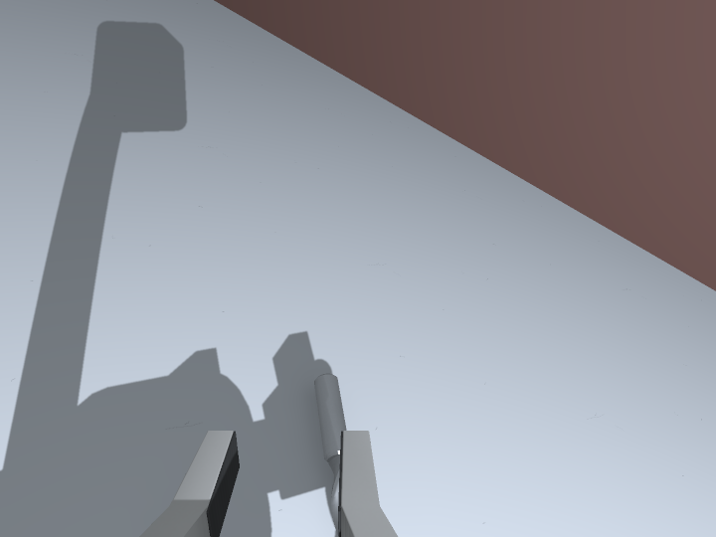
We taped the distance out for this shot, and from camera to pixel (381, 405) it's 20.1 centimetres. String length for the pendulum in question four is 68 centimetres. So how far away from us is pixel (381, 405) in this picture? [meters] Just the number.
0.201
